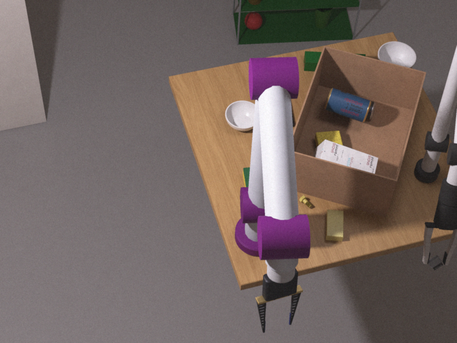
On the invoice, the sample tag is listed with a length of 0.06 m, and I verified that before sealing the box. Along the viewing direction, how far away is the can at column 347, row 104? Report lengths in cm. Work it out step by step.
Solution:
Actual size ≈ 12.1 cm
Opposite edges: (327, 98), (367, 111)
Size in the image = √((367 - 327)² + (111 - 98)²) = 42 px
Focal length ≈ 980 px
Distance = focal length · actual size / size in the image = 980 · 12.1 / 42 = 282.3 cm
